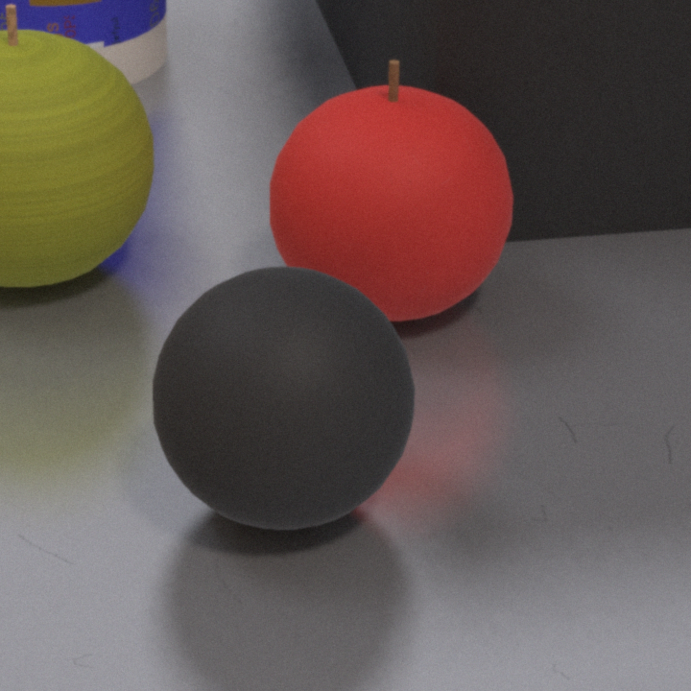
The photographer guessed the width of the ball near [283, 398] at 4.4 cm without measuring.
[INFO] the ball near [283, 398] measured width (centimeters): 5.5
